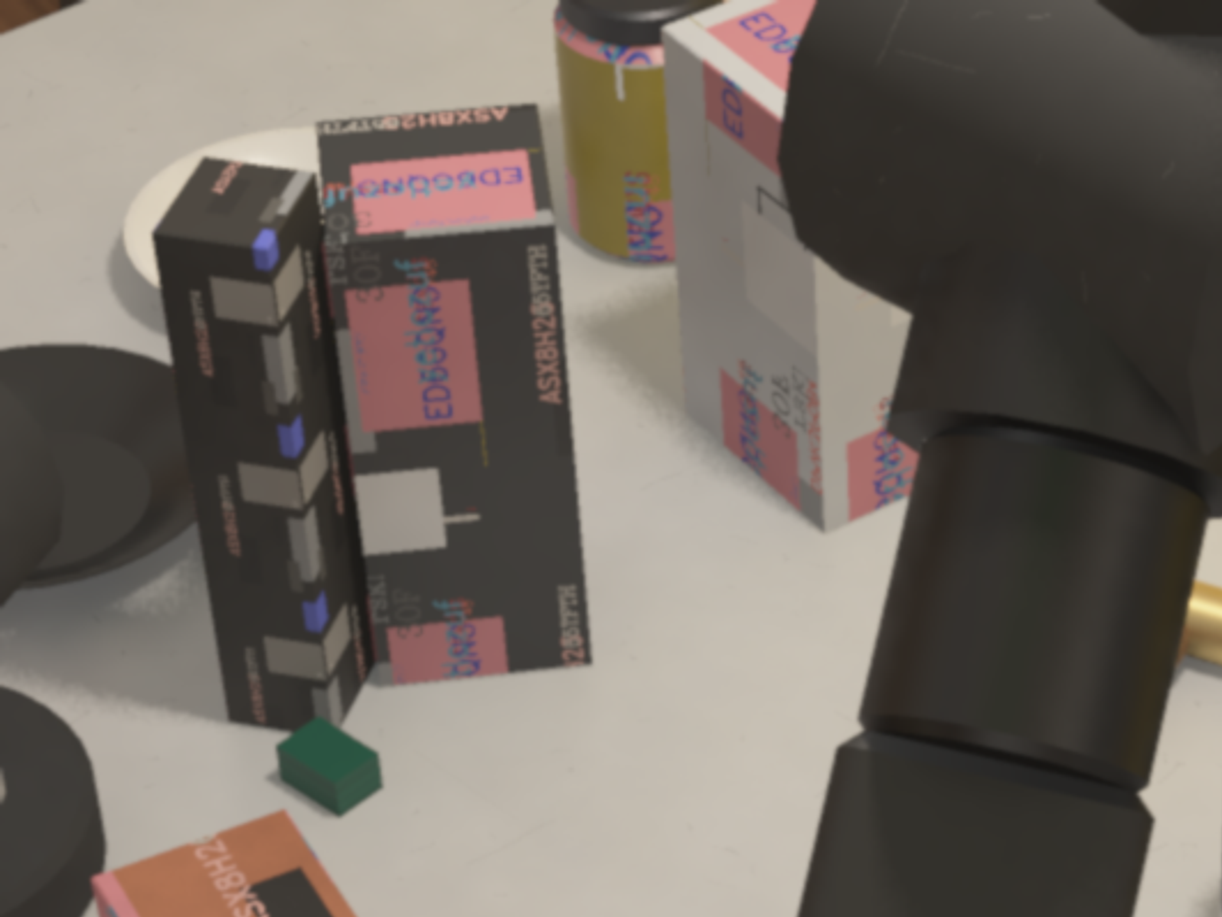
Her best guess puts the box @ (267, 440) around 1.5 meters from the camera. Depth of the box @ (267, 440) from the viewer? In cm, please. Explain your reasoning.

True size: about 5.5 cm
Edges: (187, 452), (347, 432)
Size in pixels = sqrt((347 - 187)^2 + (452 - 432)^2) = 161 px
Focal length: about 4360 px
Depth = focal length * true size / size in pixels = 4360 * 5.5 / 161 = 148.9 cm
